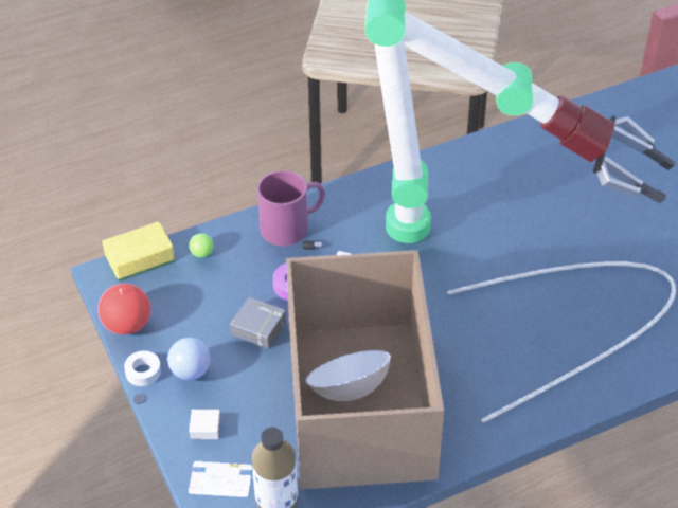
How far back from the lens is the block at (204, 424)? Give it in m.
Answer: The block at (204, 424) has a depth from the camera of 1.93 metres.
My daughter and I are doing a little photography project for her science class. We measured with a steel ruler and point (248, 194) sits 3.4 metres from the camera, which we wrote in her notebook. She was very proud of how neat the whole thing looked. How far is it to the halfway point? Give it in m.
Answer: It works out to 1.7 metres.
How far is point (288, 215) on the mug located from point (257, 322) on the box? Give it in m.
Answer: As the crow flies, point (288, 215) on the mug to point (257, 322) on the box is 0.21 metres.
